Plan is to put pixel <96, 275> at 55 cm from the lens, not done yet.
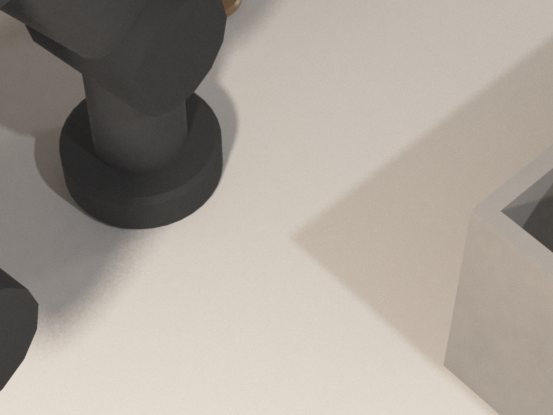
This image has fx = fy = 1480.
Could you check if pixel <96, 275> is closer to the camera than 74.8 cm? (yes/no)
no

